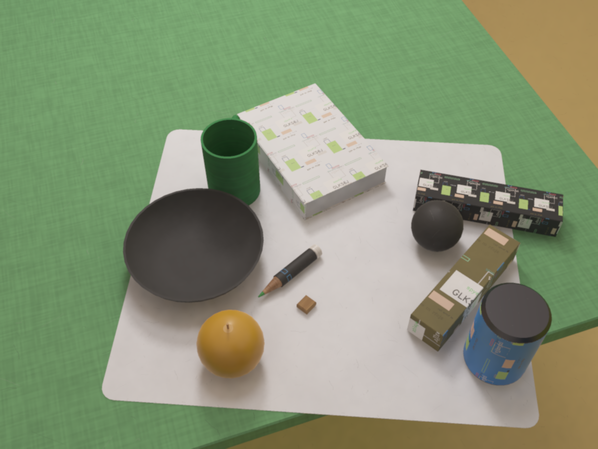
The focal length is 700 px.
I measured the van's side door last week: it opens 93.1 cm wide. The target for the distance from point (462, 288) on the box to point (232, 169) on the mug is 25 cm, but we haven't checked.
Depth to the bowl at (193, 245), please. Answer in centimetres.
92 cm

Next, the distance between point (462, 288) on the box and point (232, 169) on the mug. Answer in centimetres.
32.4 cm

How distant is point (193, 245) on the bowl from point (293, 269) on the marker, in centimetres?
14 cm

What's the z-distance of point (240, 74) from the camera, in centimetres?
113.4 cm

